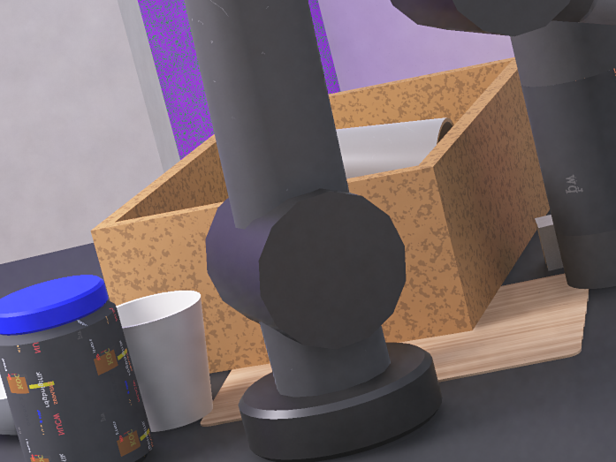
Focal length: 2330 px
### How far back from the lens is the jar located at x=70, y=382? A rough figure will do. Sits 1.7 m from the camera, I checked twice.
The camera is 1.7 m from the jar located at x=70, y=382.

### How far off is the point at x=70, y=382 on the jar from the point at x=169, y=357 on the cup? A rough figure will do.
I get 0.1 m.

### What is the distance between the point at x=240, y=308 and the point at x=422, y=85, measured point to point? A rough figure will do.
It comes to 0.6 m.

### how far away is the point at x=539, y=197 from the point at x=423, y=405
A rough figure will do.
0.6 m

